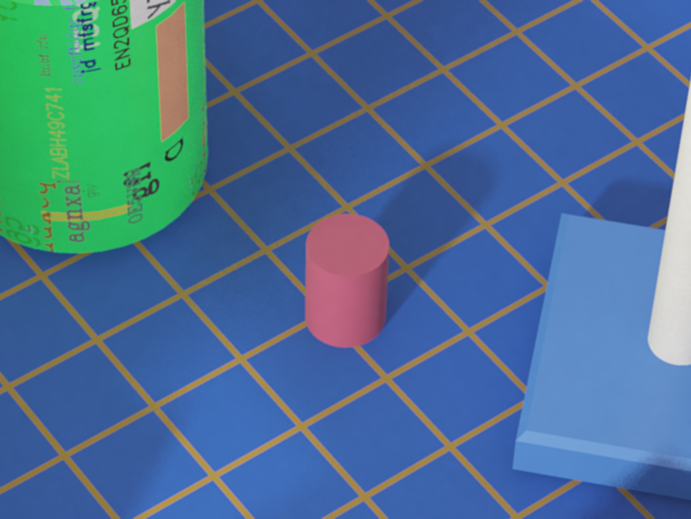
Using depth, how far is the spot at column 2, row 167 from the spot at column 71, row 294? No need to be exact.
Approx. 4 cm.
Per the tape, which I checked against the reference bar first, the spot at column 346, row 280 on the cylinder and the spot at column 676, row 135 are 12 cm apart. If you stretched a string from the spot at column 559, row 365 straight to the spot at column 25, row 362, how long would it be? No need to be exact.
Approx. 13 cm.
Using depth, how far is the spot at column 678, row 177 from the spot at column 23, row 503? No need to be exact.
Approx. 17 cm.
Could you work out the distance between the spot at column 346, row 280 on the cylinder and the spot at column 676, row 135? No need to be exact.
12 cm.
